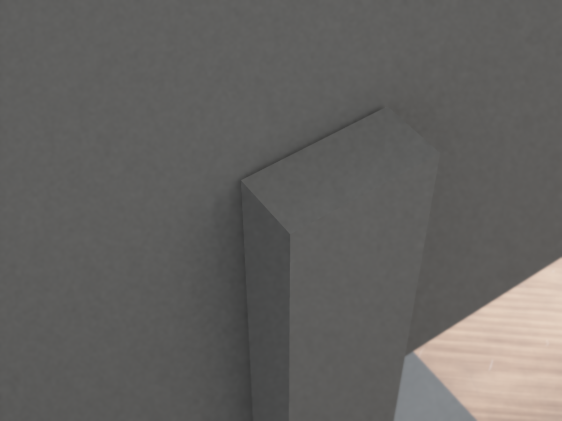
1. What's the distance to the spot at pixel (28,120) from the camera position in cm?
22.5 centimeters
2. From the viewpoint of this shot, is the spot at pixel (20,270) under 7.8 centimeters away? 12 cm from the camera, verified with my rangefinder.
No
